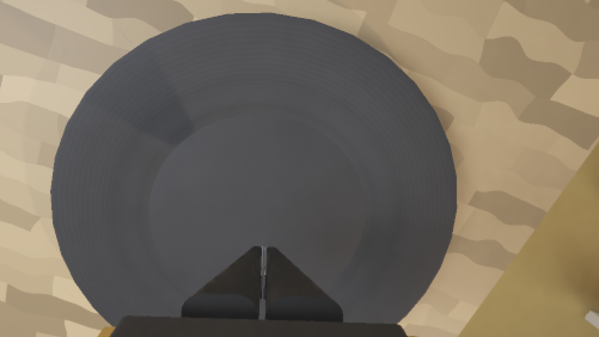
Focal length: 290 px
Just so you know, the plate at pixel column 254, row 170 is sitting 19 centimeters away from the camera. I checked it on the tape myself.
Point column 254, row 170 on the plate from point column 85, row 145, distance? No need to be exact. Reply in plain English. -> Going straight from point column 254, row 170 on the plate to point column 85, row 145 covers 10 centimeters.
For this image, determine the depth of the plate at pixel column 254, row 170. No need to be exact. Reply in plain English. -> The plate at pixel column 254, row 170 has a depth from the camera of 19 centimeters.
